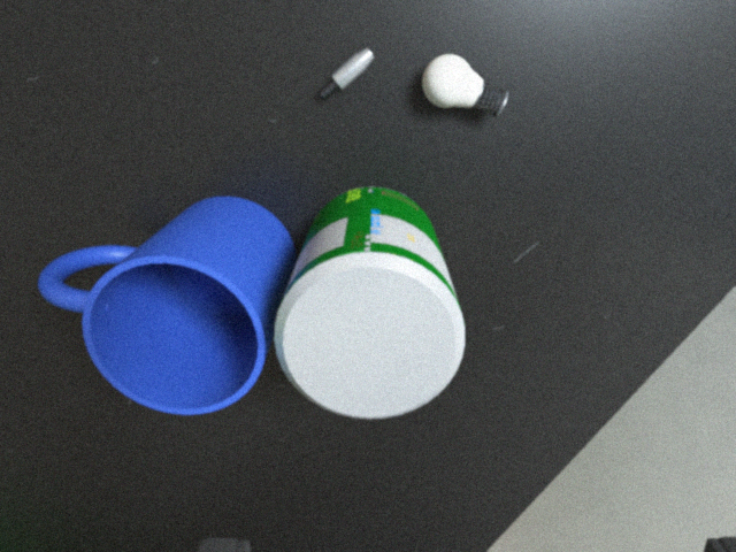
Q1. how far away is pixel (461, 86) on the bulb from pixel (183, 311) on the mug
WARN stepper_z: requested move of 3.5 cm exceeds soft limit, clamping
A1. 19.2 cm

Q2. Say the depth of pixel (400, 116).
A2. 26.9 cm

